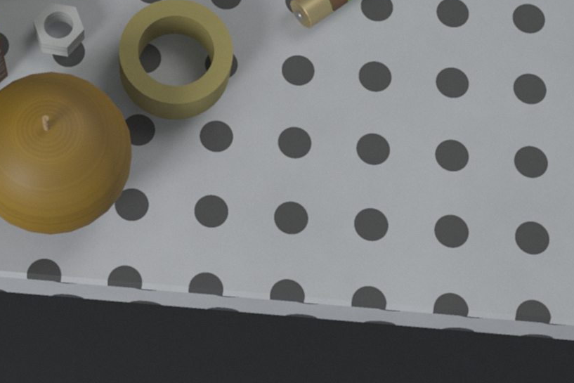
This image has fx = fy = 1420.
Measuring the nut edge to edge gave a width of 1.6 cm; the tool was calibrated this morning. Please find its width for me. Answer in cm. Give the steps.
True size = 1.6 cm (your figure)
So the width is 1.6 cm.
